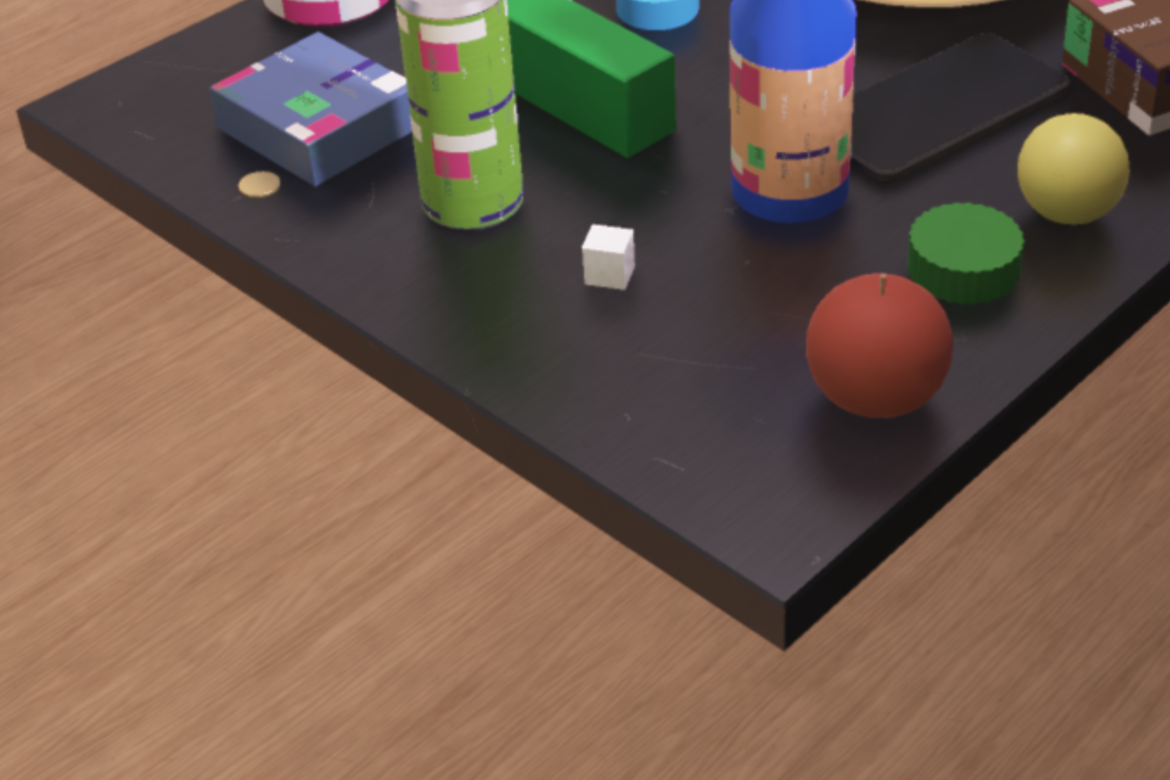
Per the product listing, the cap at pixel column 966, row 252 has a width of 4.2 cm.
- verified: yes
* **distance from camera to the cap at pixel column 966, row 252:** 72.9 cm
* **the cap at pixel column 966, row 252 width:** 4.2 cm
